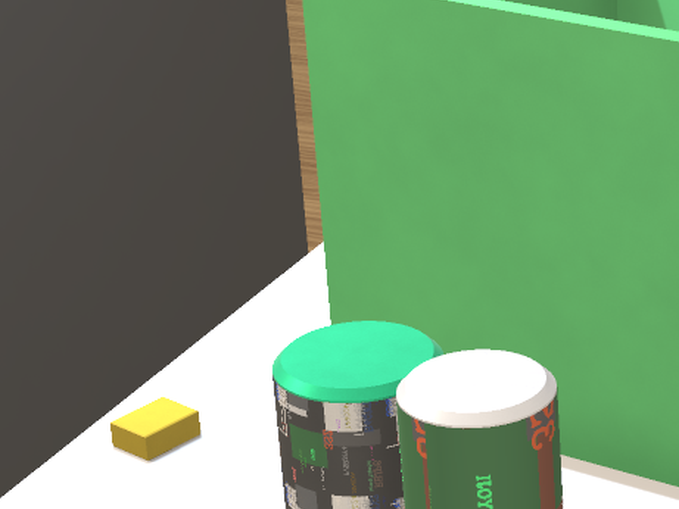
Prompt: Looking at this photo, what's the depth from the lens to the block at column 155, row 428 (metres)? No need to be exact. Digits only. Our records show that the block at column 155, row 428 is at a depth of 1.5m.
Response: 1.5

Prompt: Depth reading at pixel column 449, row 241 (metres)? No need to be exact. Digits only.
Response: 1.5

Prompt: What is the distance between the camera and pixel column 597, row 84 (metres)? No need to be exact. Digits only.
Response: 1.4

